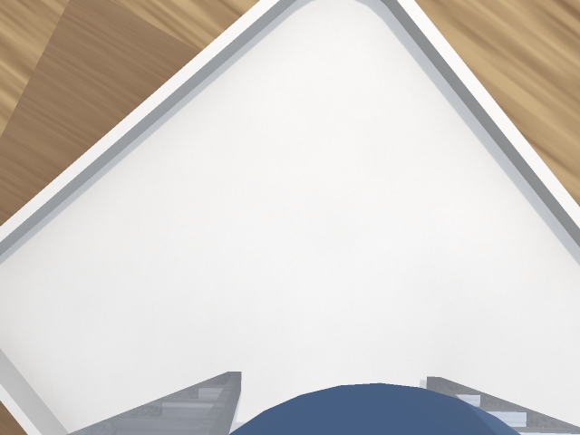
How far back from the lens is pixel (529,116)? 13.2 centimeters
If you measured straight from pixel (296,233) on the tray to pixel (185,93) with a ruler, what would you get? 5.4 centimeters
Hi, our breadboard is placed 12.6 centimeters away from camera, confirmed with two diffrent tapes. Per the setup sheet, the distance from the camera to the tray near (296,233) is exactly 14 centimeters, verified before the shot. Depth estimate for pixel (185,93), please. 13.8 centimeters
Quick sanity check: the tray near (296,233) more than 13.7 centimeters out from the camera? yes
